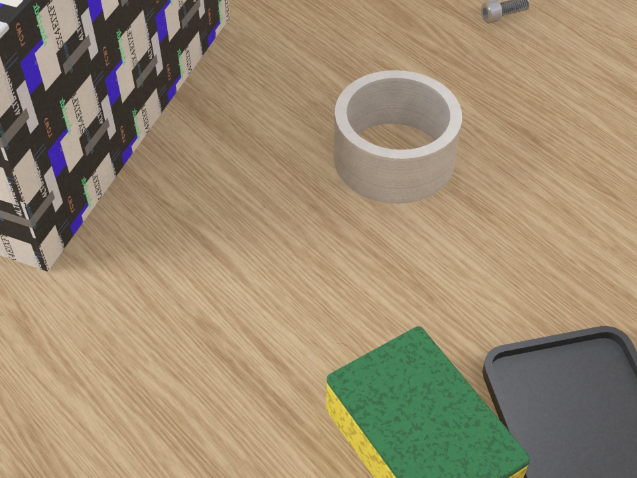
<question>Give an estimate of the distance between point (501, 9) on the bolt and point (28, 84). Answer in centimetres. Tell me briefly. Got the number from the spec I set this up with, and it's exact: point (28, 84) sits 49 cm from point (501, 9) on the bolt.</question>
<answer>Based on your figure, 49 cm.</answer>
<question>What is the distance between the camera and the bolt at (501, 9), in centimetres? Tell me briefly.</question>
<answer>Depth: 94.5 cm.</answer>
